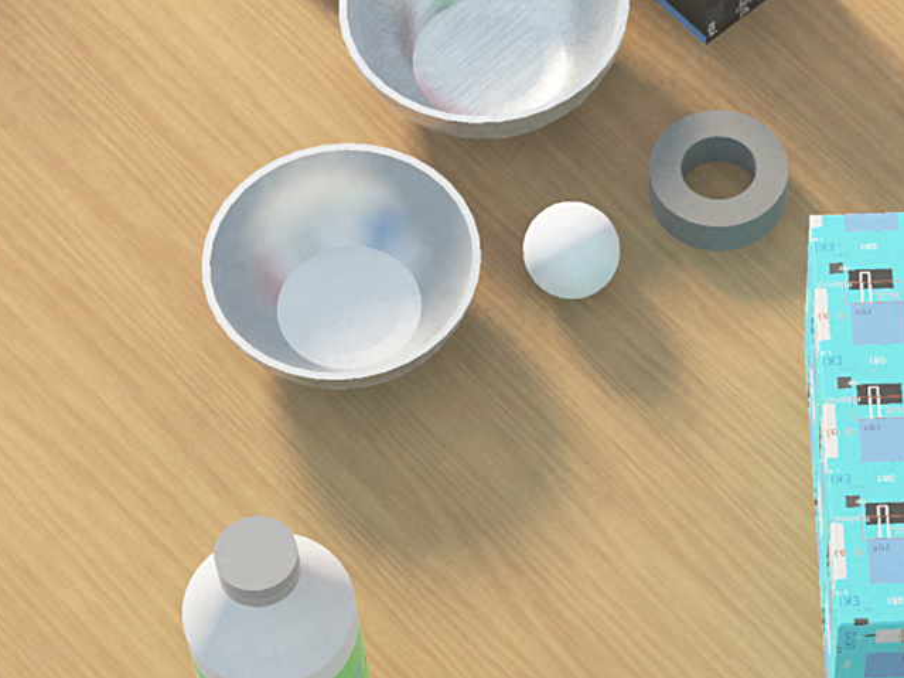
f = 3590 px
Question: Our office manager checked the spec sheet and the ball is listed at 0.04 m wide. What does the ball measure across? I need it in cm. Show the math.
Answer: True span ≈ 4.0 cm, as given
There's nothing to calculate: the width is 4.0 cm.
